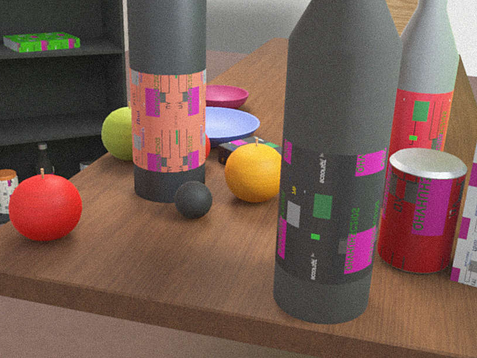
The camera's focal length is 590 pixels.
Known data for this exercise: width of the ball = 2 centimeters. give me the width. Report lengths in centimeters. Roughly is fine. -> 2 centimeters
